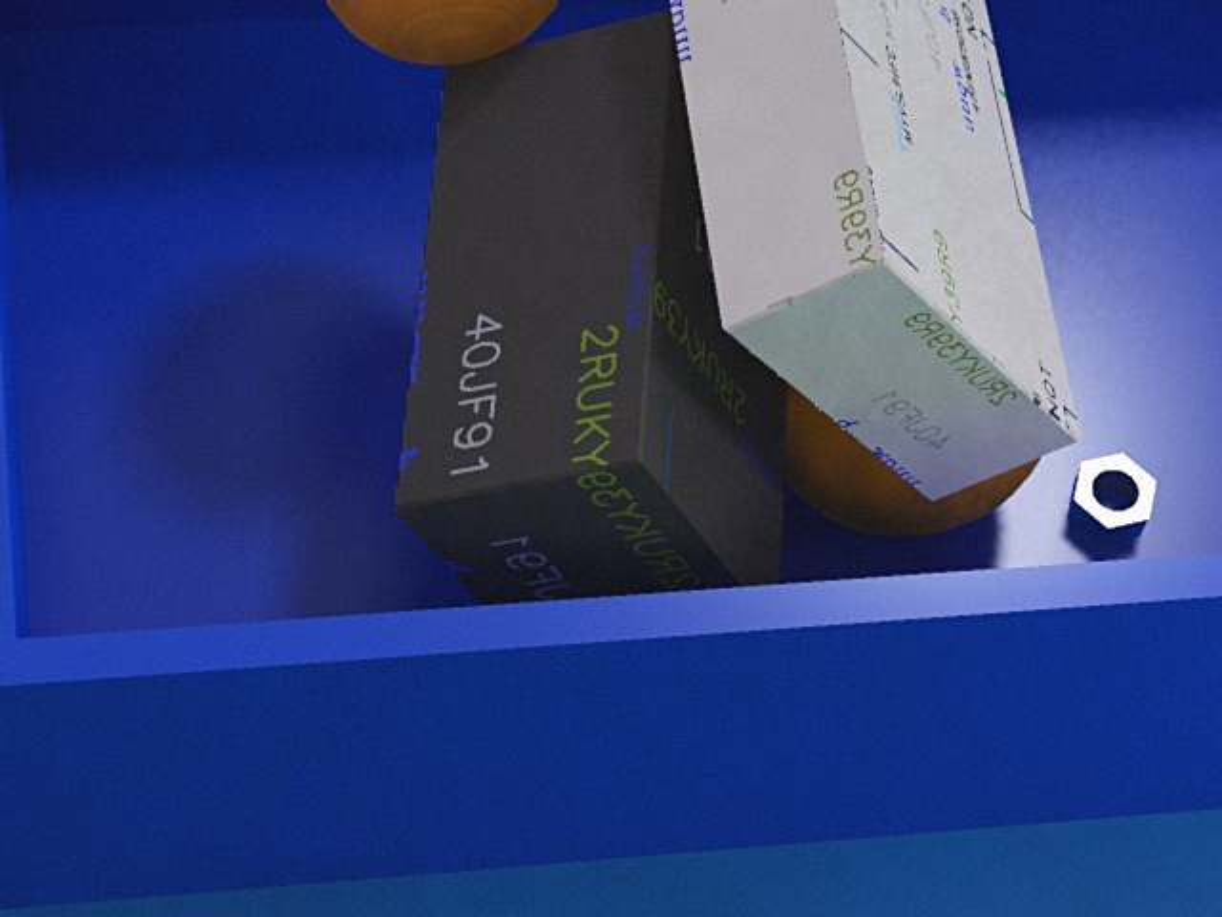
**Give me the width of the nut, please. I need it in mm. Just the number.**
20

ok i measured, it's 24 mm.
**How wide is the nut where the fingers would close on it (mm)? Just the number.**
24

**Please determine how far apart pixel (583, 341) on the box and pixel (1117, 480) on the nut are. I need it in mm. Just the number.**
222

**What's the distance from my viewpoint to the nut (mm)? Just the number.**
1057

